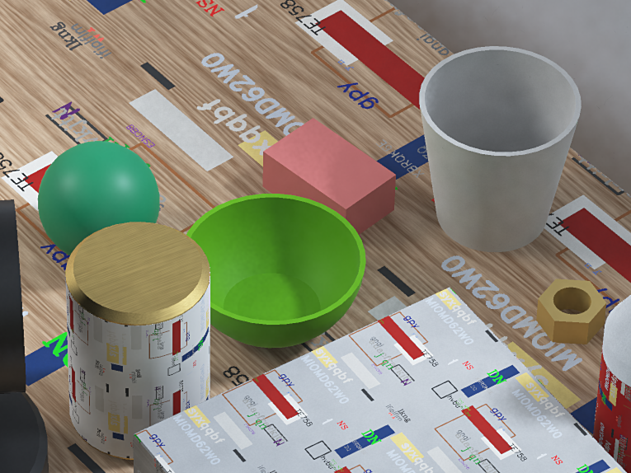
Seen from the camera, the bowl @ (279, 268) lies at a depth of 7.2 feet.
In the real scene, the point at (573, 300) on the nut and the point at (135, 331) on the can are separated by 0.9 feet, point to point.
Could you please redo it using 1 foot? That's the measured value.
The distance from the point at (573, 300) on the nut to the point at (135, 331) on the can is 1 foot.
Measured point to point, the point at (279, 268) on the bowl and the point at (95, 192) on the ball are 0.4 feet apart.
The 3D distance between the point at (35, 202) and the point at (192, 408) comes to 0.9 feet.
